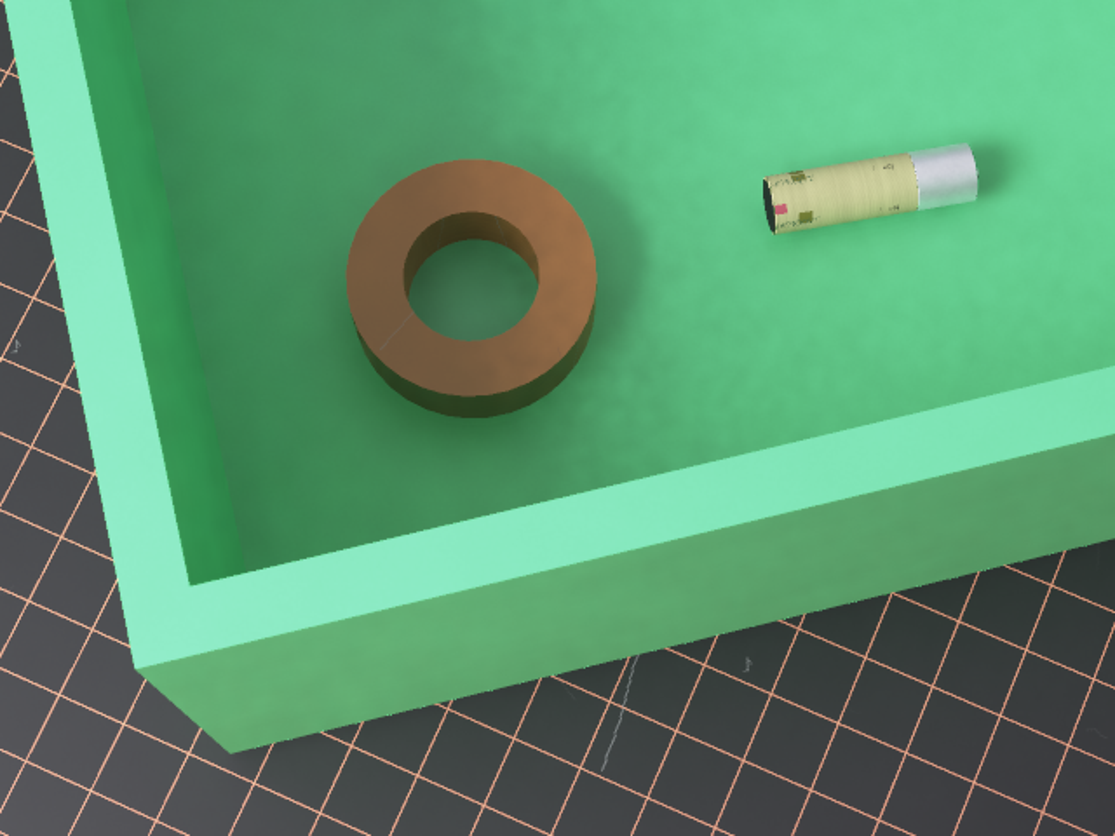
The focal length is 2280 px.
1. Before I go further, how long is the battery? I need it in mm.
51
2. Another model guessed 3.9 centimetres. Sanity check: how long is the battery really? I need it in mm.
51
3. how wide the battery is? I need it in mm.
14
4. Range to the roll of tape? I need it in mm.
539
